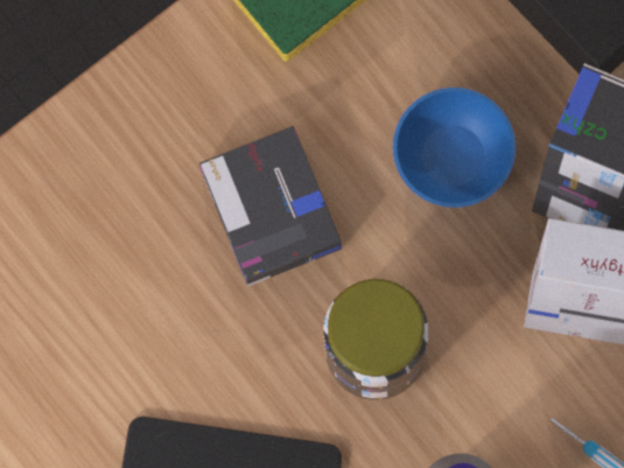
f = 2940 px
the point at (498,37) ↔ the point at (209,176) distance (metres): 0.24
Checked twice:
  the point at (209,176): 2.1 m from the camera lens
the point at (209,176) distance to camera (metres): 2.1
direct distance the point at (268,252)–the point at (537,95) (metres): 0.23
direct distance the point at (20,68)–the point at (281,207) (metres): 0.92
